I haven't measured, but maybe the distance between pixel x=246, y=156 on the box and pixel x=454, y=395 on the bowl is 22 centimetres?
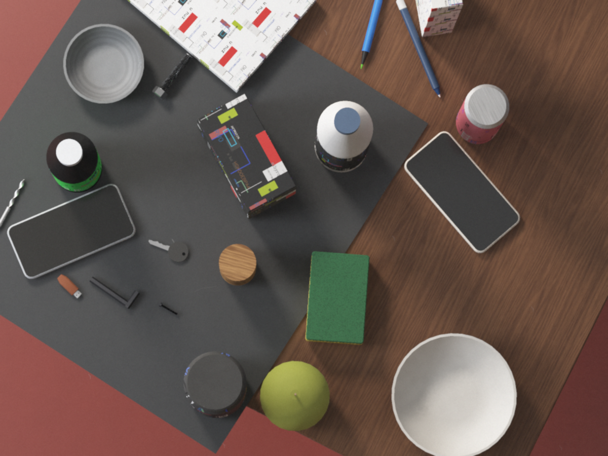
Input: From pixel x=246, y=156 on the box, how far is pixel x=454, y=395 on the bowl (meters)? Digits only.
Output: 0.38
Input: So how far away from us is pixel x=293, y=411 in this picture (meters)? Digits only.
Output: 3.03
